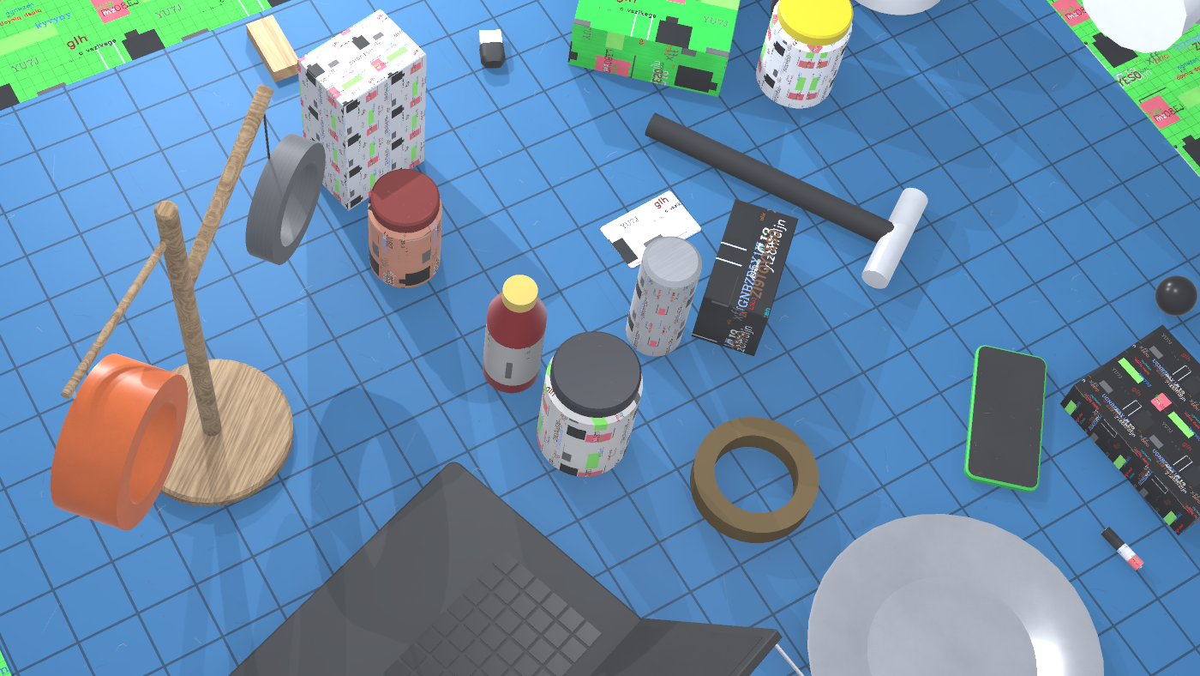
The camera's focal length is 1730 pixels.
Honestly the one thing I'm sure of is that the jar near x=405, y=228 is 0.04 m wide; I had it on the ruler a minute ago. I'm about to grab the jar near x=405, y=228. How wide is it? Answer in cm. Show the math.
True span = 4.0 cm (your figure)
There's nothing to calculate: the width is 4.0 cm.
